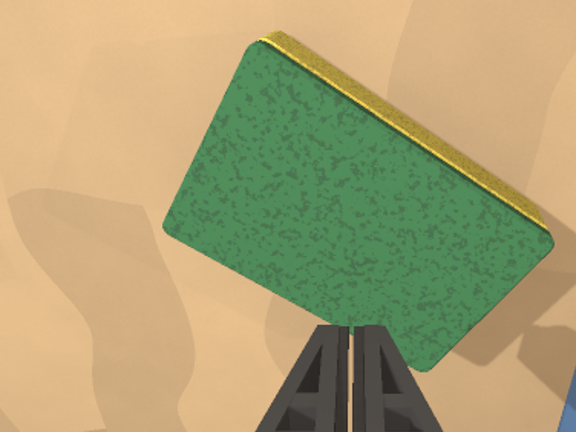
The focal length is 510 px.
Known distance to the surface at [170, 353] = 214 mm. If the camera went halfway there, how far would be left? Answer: It works out to 107 mm.
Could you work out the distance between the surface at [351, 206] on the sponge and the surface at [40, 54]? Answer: Straight line: 103 mm.
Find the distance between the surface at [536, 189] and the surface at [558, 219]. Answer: I get 14 mm.
